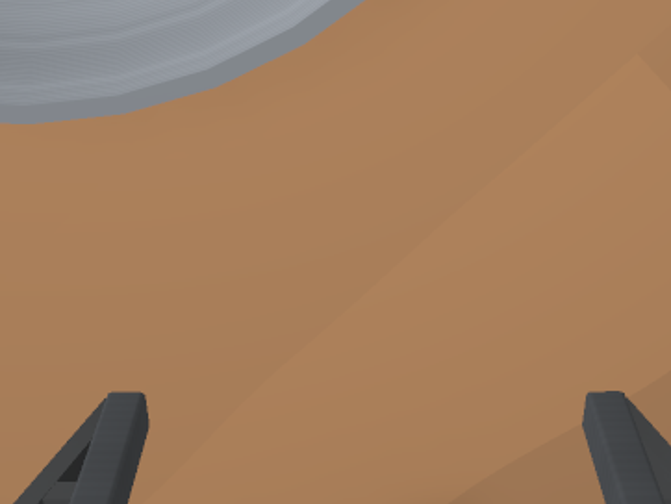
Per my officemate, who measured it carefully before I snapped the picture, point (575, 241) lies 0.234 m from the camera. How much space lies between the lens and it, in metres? 0.234 m.
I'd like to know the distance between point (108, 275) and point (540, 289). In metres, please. ~0.105 m.
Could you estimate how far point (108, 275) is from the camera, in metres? ~0.238 m.
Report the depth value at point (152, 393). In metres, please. ~0.255 m.
